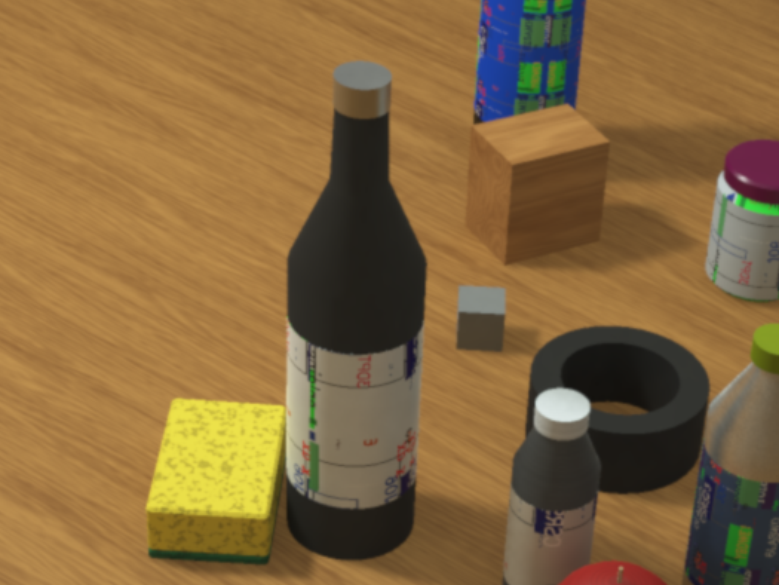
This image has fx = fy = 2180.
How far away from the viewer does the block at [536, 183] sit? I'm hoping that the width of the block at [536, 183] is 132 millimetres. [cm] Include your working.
True size ≈ 9.6 cm
Opposite edges: (467, 180), (604, 189)
Size in pixels = √((604 - 467)² + (189 - 180)²) = 137 px
Depth = focal length · true size / size in pixels = 2180 · 9.6 / 137 = 152.8 cm
